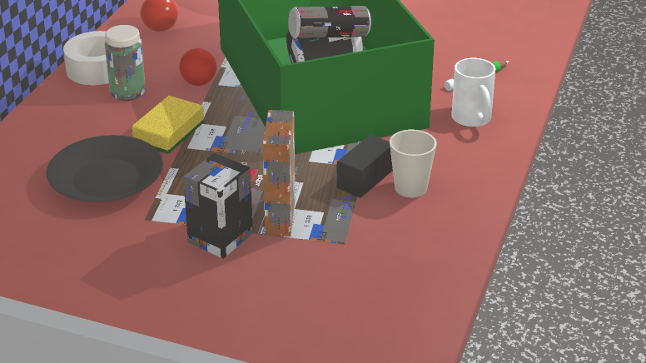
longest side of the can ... 0.14 metres.
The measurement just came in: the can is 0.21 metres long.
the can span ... 0.21 metres.
